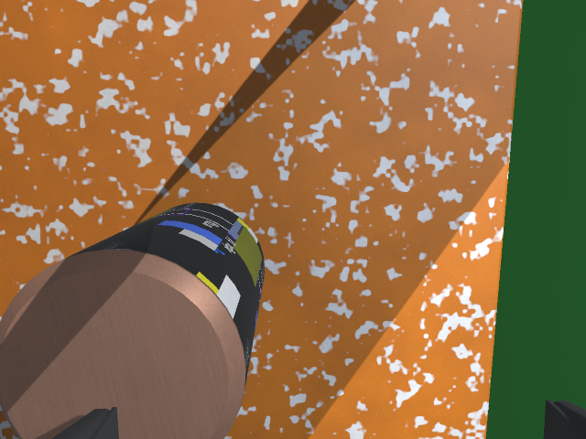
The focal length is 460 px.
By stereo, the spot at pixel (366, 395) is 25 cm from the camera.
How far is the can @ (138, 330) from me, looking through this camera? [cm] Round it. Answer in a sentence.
The depth is 12 cm.
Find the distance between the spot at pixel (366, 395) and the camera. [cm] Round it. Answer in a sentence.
It's 25 cm away.
